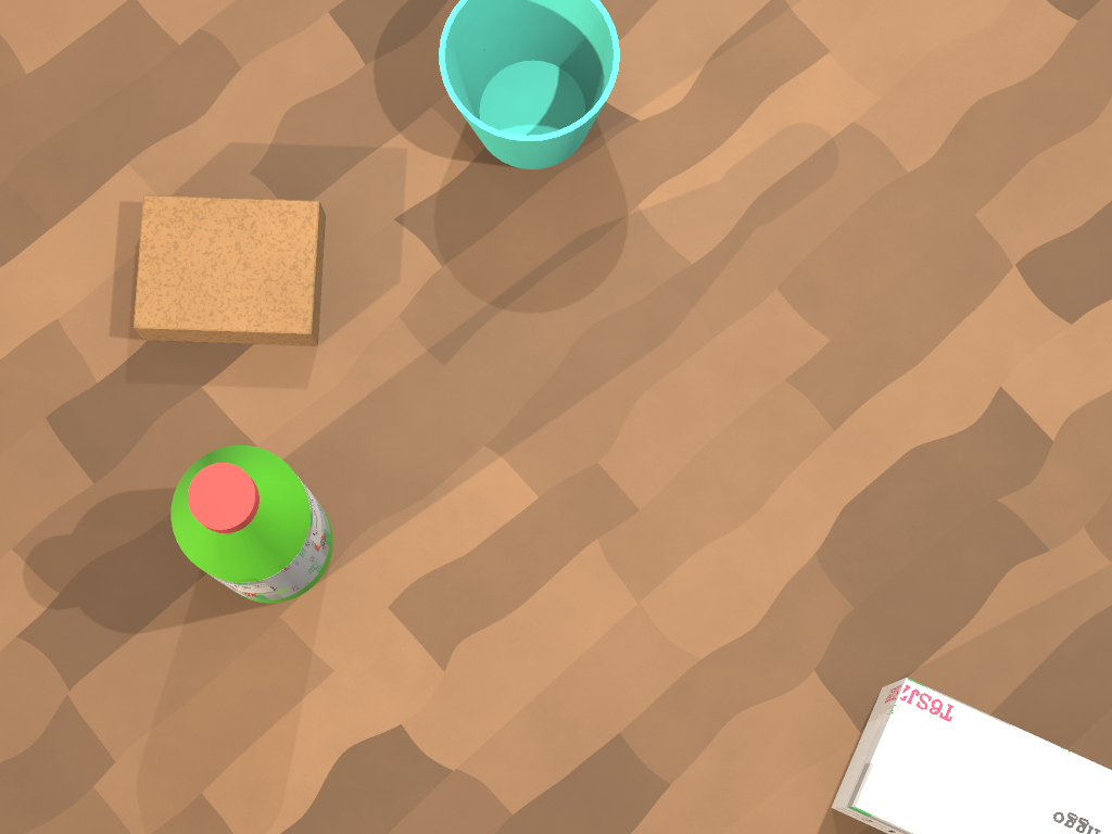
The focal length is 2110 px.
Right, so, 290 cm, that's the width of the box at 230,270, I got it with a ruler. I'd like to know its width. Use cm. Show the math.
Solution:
290 cm can't be right, so I'll go by the picture.
Depth ≈ 108.8 cm
Opposite edges: (138, 267), (321, 273)
Span in pixels = √((321 - 138)² + (273 - 267)²) = 183 px
True span = depth · span in pixels / focal length = 108.8 · 183 / 2110 = 9.4 cm
